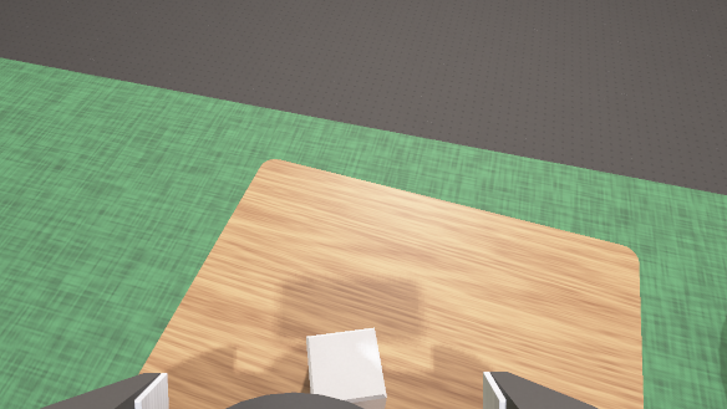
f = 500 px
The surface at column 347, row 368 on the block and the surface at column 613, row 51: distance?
~161.4 cm

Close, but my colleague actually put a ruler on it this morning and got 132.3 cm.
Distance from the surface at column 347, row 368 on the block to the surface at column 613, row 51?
132.3 cm

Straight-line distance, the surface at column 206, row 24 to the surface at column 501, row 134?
~81.7 cm

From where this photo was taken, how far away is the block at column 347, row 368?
~19.5 cm

